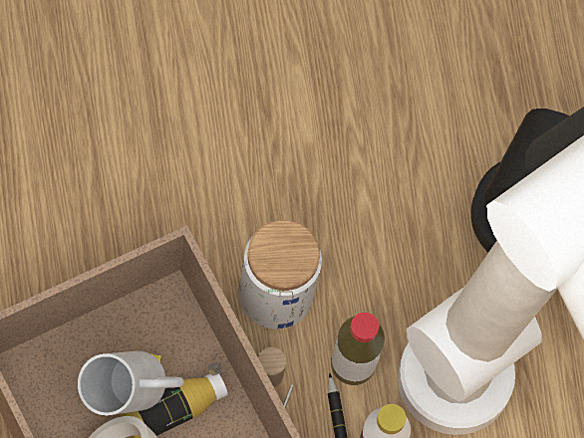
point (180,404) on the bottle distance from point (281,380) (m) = 0.13
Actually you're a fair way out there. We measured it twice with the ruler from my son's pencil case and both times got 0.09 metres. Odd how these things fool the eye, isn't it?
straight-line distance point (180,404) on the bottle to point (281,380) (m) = 0.09
